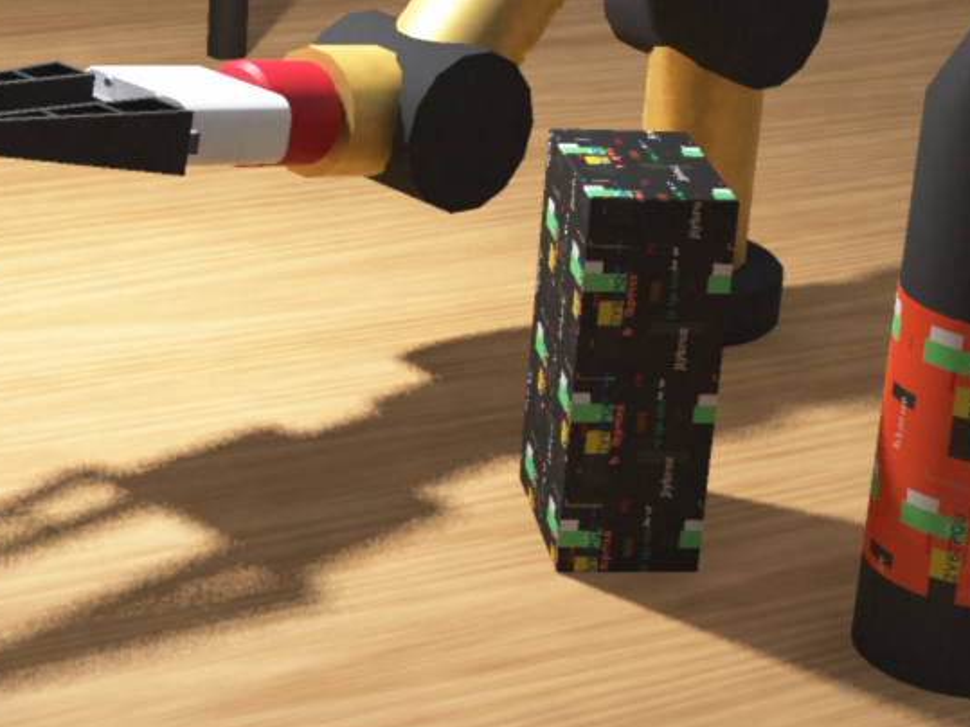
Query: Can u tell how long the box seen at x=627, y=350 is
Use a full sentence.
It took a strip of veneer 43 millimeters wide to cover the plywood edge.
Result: The longest visible dimension of the box seen at x=627, y=350 is 189 millimeters.
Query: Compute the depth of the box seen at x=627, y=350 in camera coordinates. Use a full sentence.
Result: The distance from the camera to the box seen at x=627, y=350 is 1101 millimeters.
